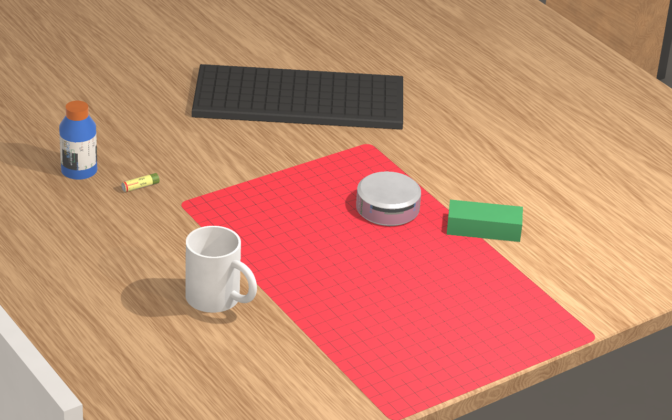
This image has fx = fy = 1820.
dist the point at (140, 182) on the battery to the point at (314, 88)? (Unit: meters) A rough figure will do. 0.3
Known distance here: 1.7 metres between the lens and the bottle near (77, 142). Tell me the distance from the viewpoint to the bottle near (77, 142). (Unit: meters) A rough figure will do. 1.7
